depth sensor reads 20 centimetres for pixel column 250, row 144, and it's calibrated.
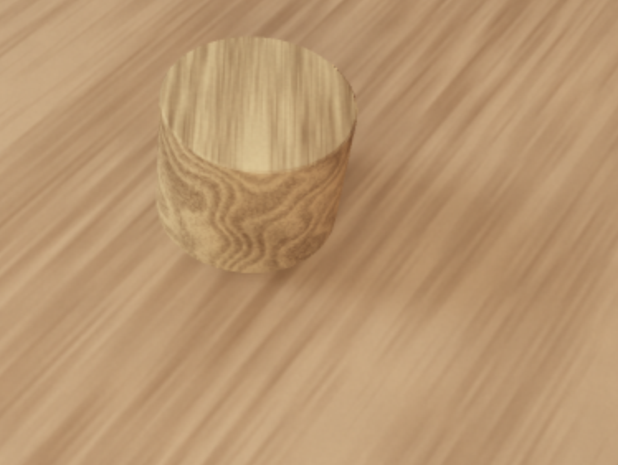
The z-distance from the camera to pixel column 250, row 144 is 20 centimetres.
